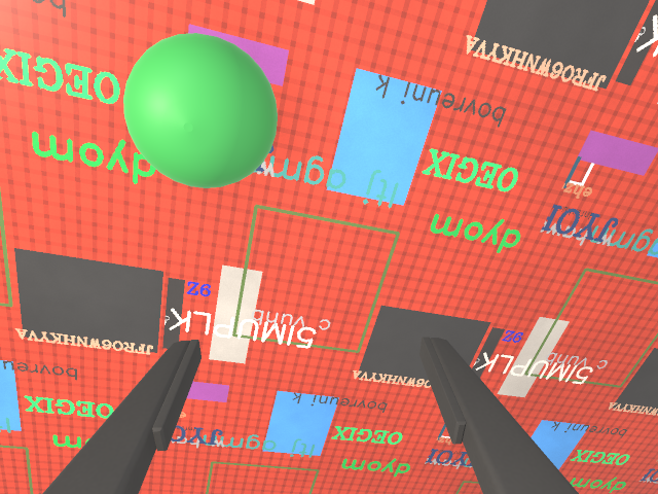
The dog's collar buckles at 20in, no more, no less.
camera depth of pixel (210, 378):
11.7in.
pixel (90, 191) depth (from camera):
9in.
